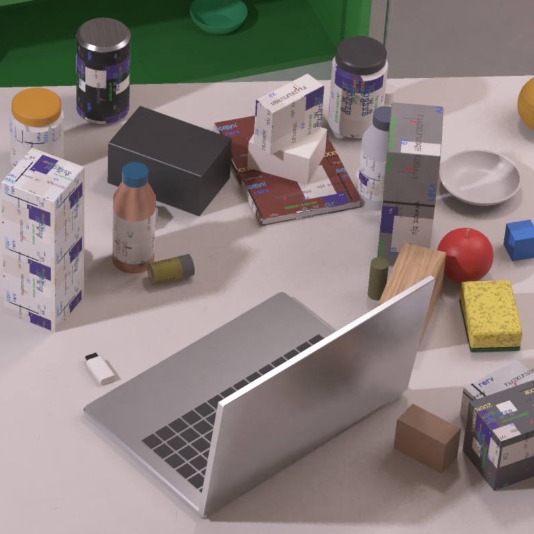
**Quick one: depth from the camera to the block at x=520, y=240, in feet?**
11 feet

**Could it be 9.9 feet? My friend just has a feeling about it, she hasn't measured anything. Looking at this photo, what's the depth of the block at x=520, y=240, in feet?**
11 feet

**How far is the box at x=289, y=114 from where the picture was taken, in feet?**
11.2 feet

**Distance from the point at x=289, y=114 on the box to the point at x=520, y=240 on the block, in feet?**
1 foot

